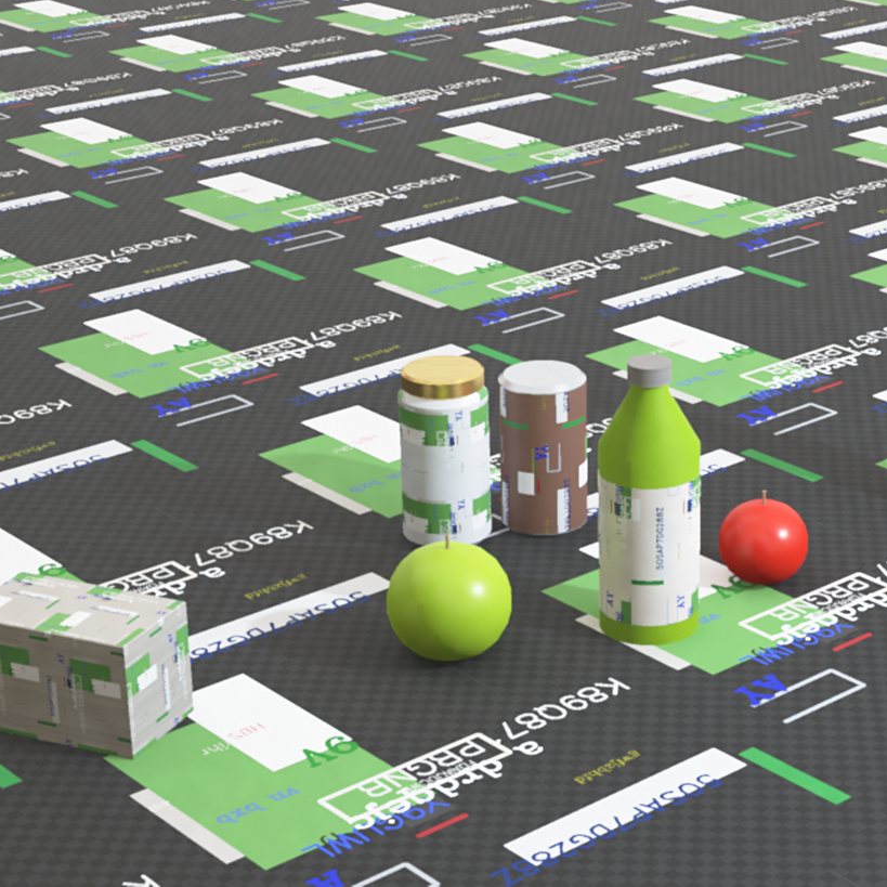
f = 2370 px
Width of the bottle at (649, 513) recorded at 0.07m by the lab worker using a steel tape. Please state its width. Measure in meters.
0.07m
